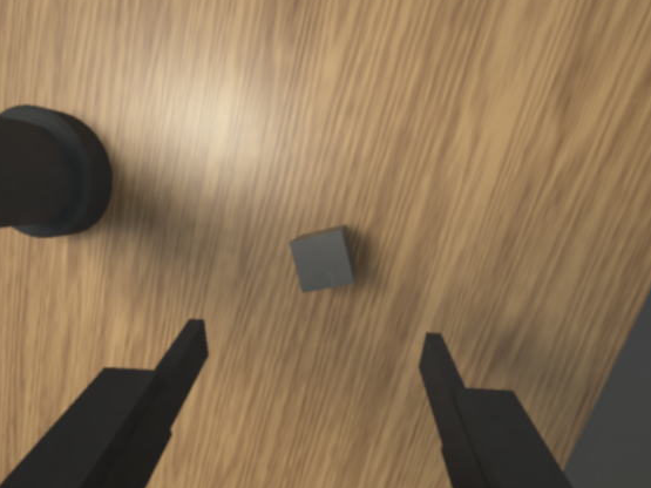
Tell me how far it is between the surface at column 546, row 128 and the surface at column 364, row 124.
10.4 centimeters

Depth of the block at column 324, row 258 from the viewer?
17.9 centimeters

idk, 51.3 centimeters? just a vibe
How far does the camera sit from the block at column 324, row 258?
17.9 centimeters

